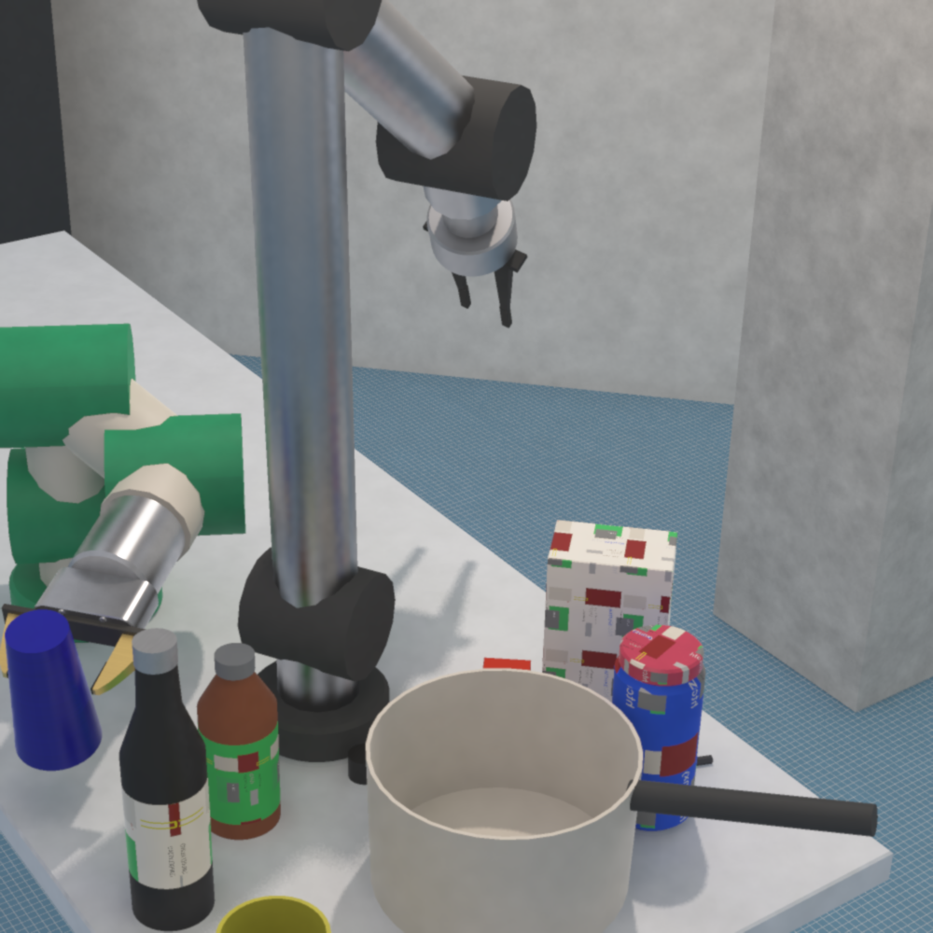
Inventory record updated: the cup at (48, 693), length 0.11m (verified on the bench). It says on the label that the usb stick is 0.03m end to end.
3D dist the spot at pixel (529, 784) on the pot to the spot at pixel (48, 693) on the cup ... 0.34m
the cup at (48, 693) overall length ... 0.11m
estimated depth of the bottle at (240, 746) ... 1.21m
